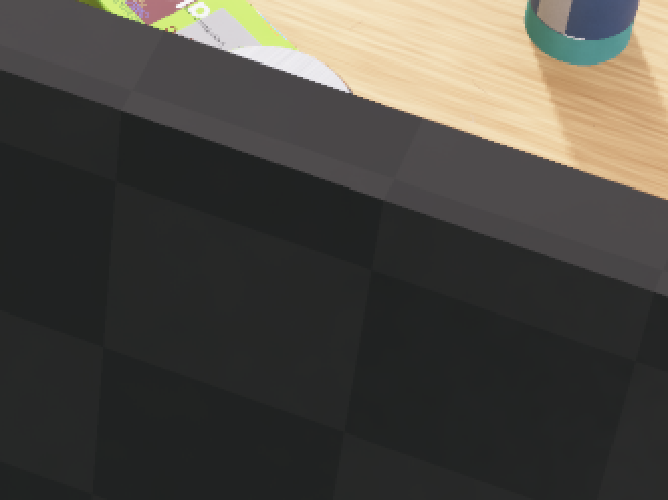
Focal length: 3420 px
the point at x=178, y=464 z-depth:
64.3 centimetres
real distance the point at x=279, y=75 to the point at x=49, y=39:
4 centimetres
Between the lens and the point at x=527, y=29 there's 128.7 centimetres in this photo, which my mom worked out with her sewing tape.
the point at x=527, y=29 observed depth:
128.7 centimetres
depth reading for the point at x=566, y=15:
126.3 centimetres
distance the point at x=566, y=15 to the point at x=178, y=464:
68.7 centimetres
